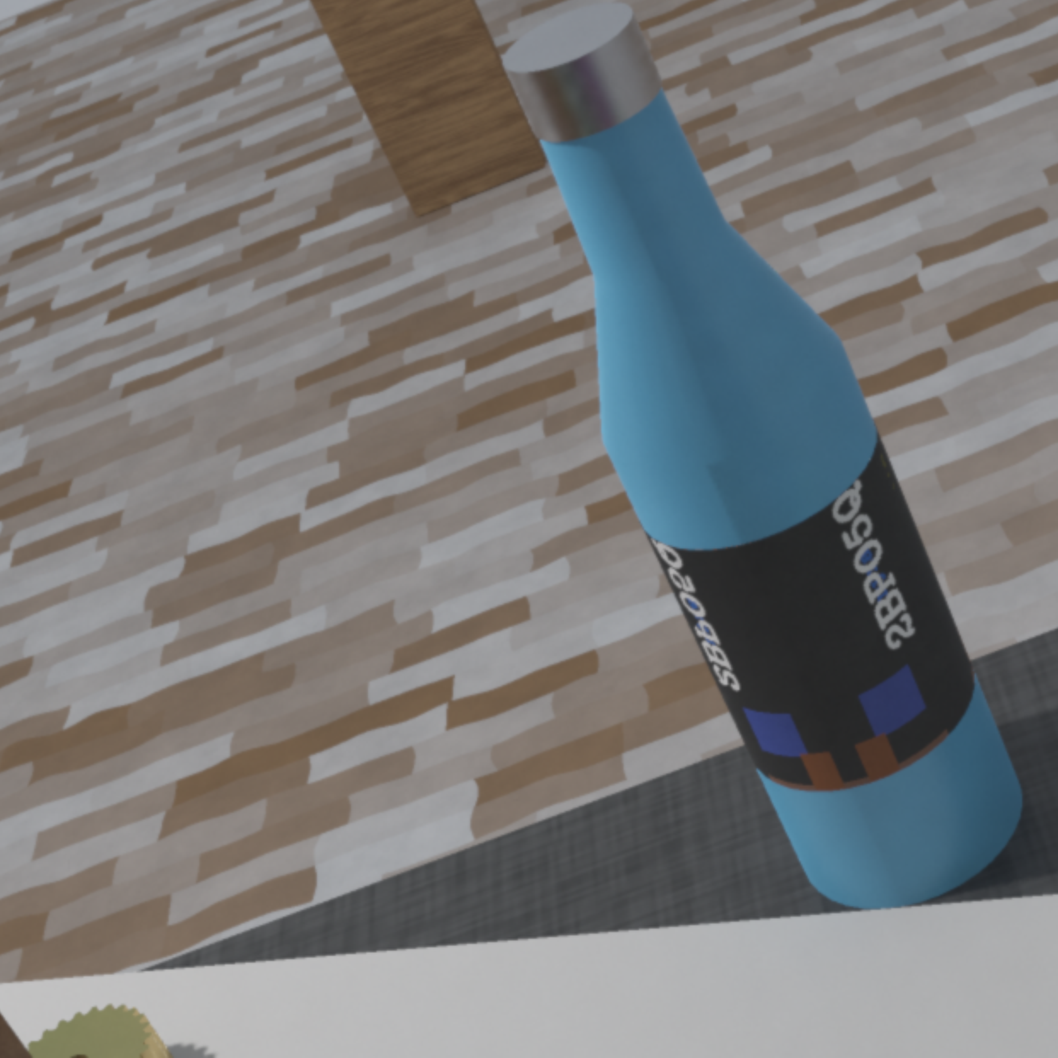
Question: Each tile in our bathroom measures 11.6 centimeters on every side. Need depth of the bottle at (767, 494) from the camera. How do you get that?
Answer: Real span ≈ 5.8 cm
Endpoints: (633, 502), (866, 407)
Apparent span = √((866 - 633)² + (502 - 407)²) = 252 px
Focal length ≈ 2490 px
Distance from the camera = focal length · real span / apparent span = 2490 · 5.8 / 252 = 57.3 cm
